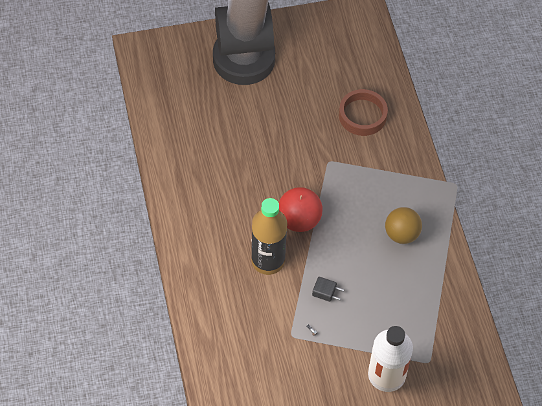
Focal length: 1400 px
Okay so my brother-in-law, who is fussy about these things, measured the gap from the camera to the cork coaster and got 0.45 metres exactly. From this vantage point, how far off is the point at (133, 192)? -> The point at (133, 192) is at a depth of 3.43 metres.
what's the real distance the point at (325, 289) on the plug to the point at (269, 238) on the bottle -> A straight line from the point at (325, 289) on the plug to the point at (269, 238) on the bottle would be 0.16 metres long.
